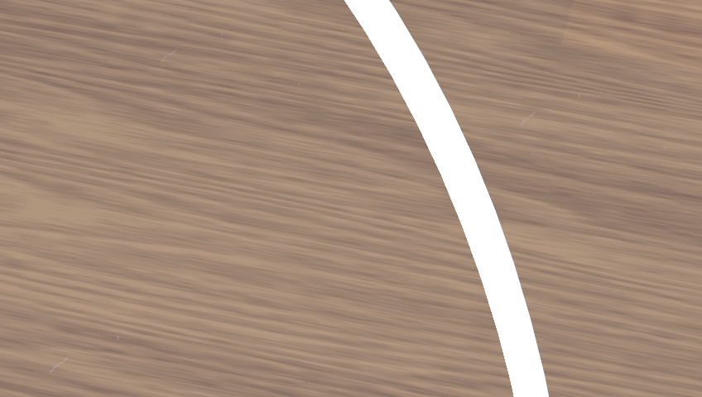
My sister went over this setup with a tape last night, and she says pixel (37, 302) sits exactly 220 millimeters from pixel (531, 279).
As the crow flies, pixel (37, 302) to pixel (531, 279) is 220 millimeters.
